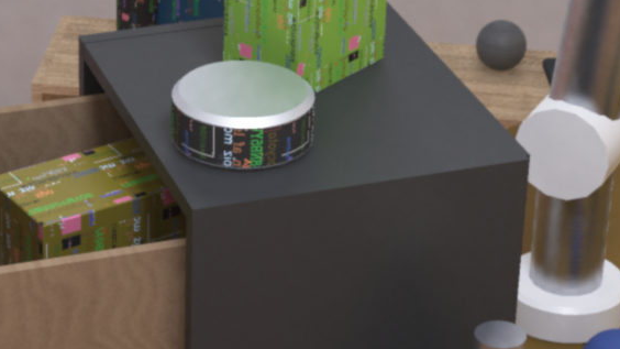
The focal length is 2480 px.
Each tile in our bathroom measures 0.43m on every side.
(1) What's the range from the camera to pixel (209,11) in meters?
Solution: 3m
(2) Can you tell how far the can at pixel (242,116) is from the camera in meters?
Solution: 1.44m
